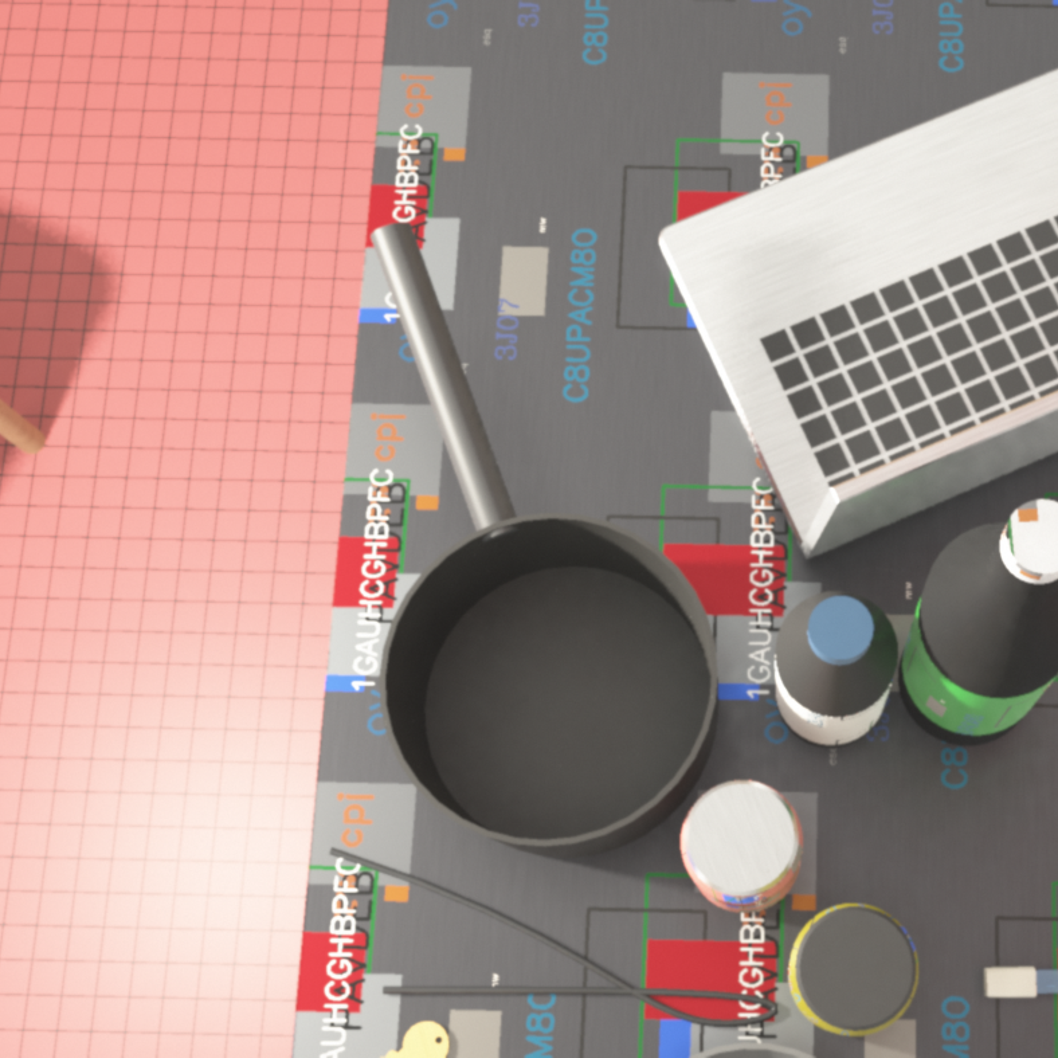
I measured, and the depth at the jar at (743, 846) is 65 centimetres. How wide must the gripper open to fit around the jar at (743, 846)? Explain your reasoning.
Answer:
Distance = 65.0 cm (as stated)
Endpoints: (691, 872), (798, 819)
Apparent span = sqrt((798 - 691)^2 + (872 - 819)^2) = 119 px
Focal length: about 1770 px
Physical span = distance * apparent span / focal length = 65.0 * 119 / 1770 = 4.4 cm
